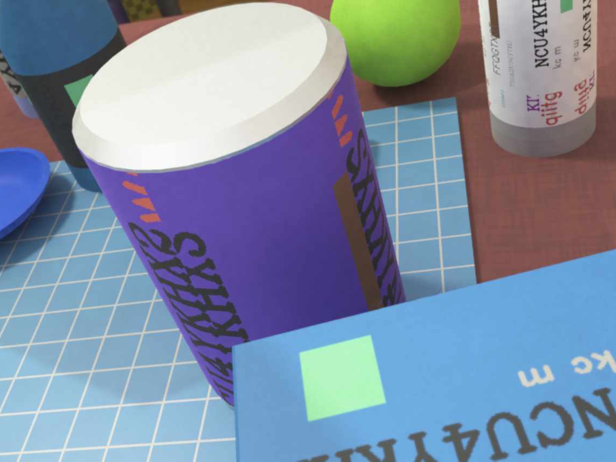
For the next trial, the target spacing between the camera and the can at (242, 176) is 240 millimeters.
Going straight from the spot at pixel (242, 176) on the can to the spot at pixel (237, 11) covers 64 millimeters.
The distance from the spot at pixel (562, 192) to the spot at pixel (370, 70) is 107 millimeters.
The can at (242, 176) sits 170 millimeters from the camera.
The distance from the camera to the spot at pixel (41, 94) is 327 millimeters.
